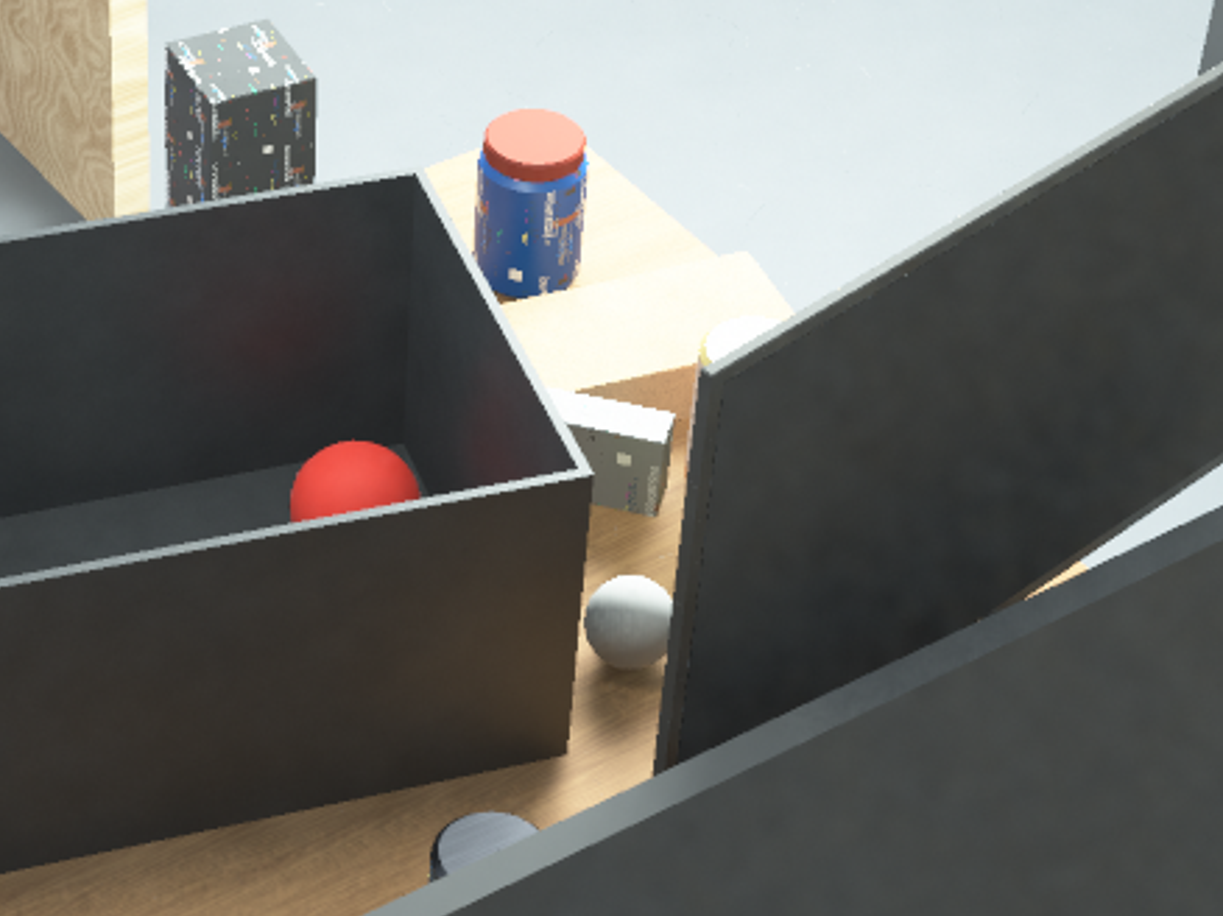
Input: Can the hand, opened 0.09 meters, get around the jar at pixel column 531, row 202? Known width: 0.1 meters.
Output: No.
